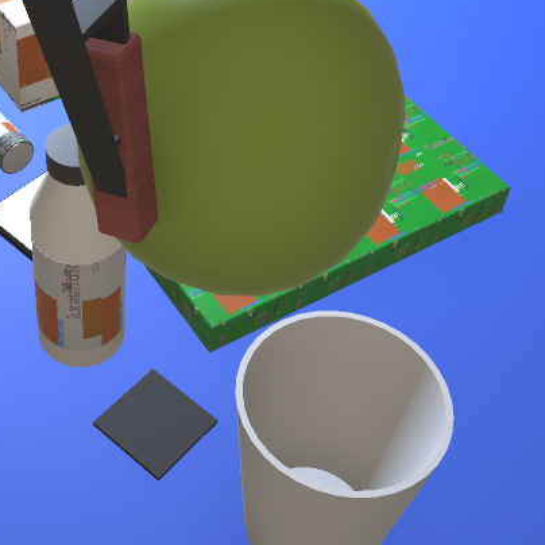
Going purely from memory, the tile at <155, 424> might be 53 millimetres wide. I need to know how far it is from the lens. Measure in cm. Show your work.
Actual span ≈ 4.6 cm
Opposite edges: (126, 394), (185, 453)
Apparent span = √((185 − 126)² + (453 − 394)²) = 83 px
Focal length ≈ 1070 px
Depth = focal length × actual span ÷ apparent span = 1070 × 4.6 ÷ 83 = 59.3 cm
